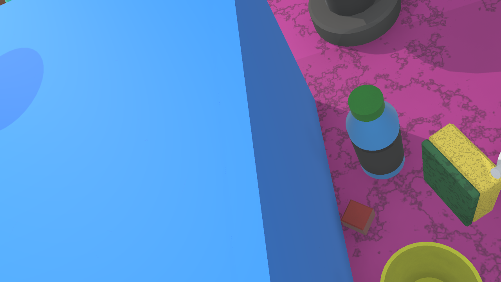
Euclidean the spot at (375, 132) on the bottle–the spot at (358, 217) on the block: 10.4 centimetres
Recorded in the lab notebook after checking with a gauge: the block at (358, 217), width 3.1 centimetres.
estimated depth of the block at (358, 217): 47.3 centimetres
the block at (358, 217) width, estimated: 3.1 centimetres
